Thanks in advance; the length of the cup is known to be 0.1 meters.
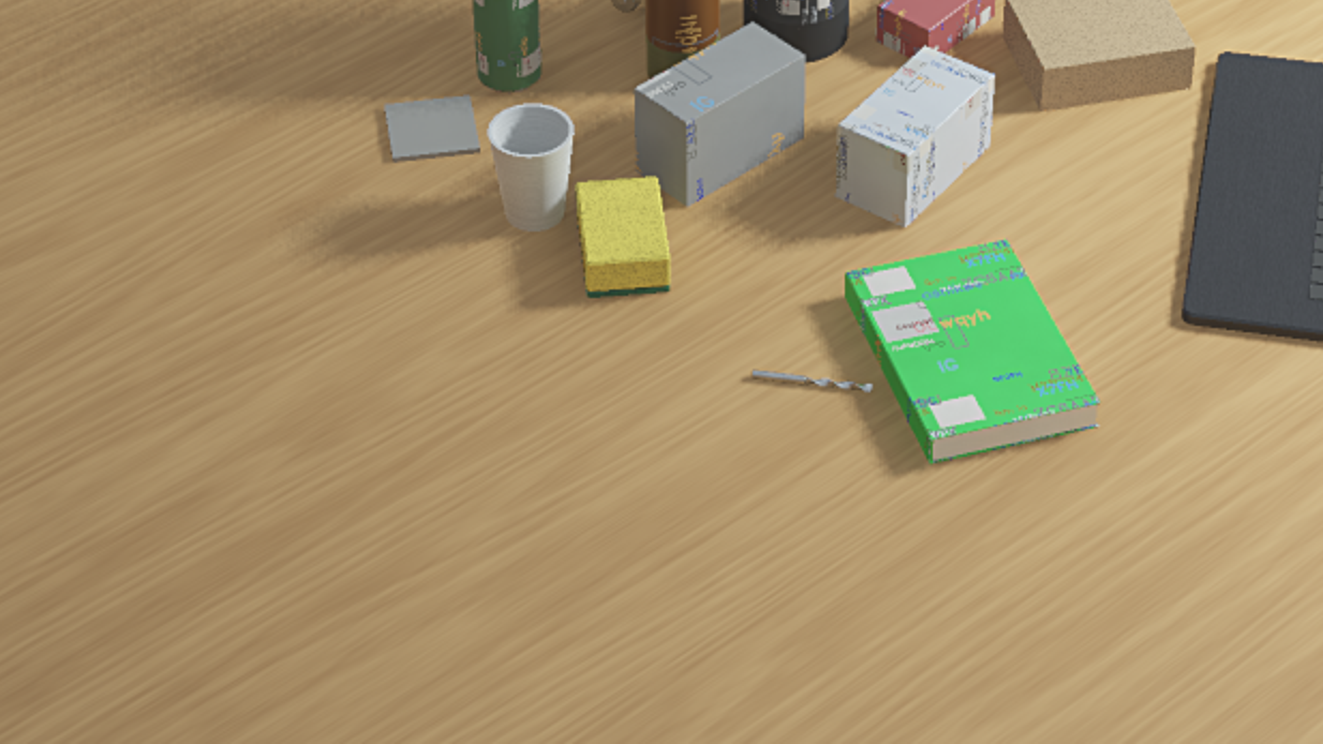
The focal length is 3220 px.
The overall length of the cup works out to 0.1 meters.
